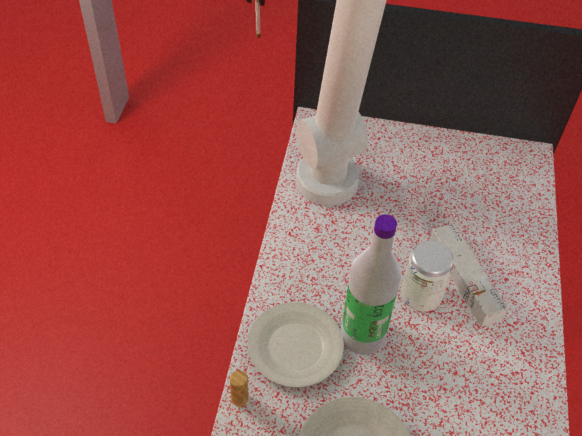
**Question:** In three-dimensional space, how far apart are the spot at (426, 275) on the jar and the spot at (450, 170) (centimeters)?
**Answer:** About 36.6 cm.

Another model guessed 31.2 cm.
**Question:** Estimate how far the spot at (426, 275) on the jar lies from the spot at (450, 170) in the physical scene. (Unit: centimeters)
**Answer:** About 36.6 cm.

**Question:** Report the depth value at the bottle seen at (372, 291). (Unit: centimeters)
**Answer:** About 108 cm.

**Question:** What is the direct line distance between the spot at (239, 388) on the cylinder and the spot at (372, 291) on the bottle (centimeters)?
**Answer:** About 24.8 cm.

